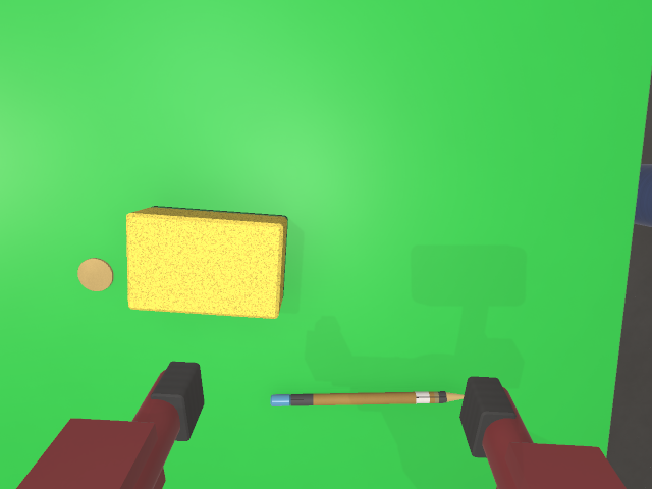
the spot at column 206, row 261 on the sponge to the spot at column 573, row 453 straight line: 19.5 centimetres
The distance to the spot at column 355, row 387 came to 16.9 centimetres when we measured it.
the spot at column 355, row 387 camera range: 16.9 centimetres
